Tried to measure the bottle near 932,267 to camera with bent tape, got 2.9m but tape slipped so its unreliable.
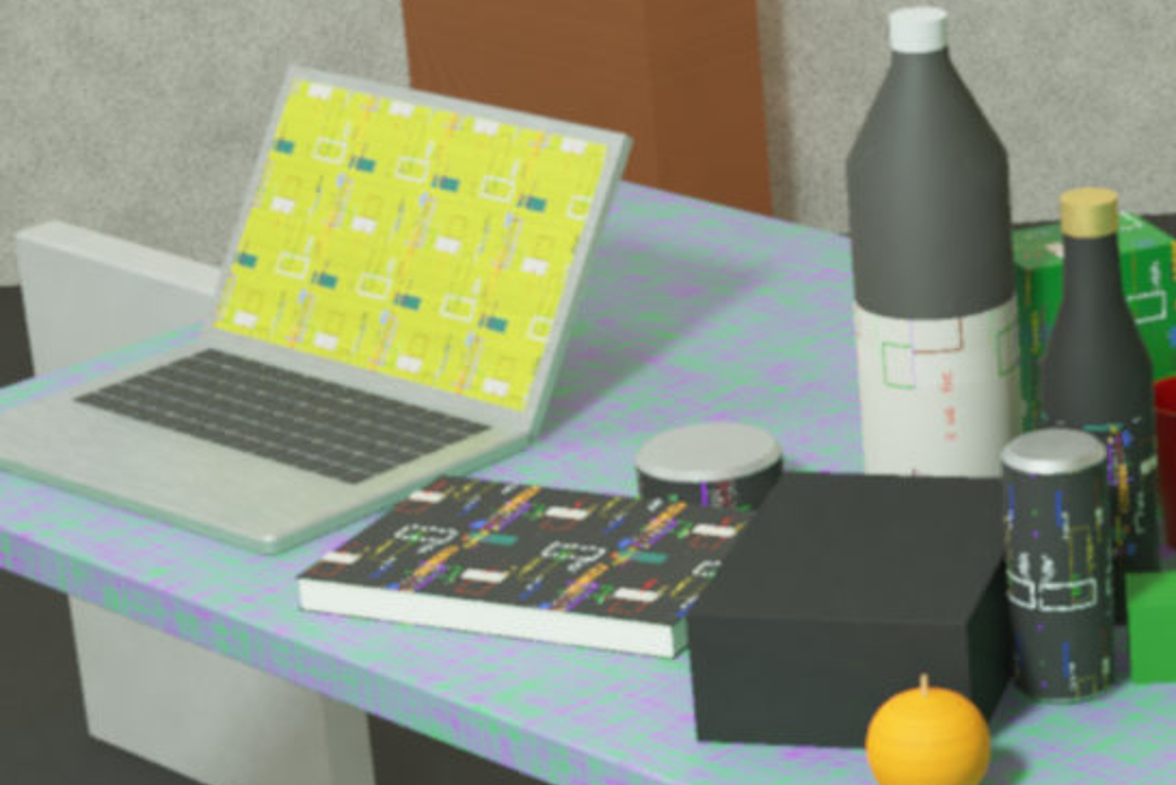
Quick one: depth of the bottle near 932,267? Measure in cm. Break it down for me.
Real size ≈ 8.7 cm
Endpoints: (851, 248), (1013, 240)
Apparent size = sqrt((1013 - 851)^2 + (248 - 240)^2) = 162 px
Focal length ≈ 4010 px
Depth = focal length * real size / apparent size = 4010 * 8.7 / 162 = 215.4 cm
